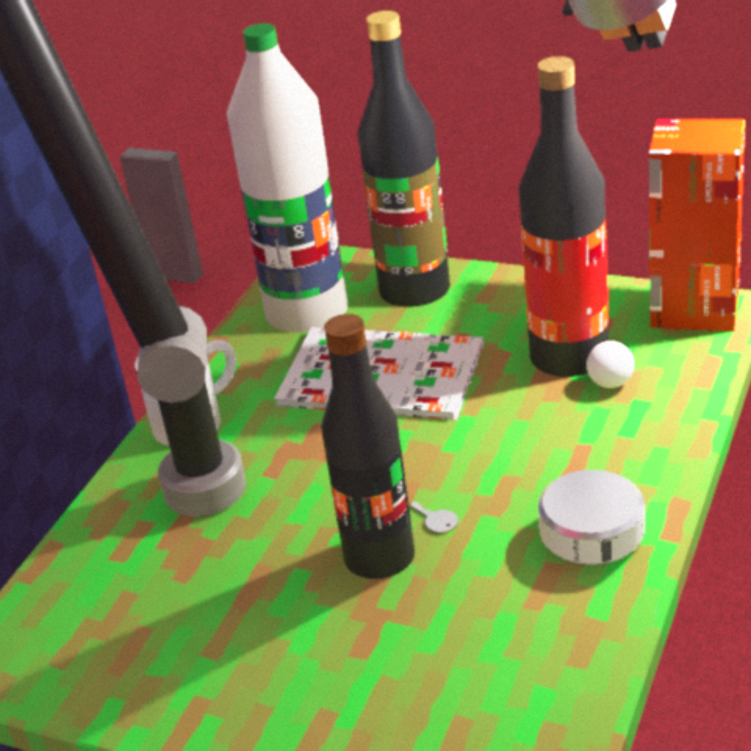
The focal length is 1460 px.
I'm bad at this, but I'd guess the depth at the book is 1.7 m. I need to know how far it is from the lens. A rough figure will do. Maybe 1.4 m.
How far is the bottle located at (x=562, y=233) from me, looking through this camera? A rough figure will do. 1.3 m.
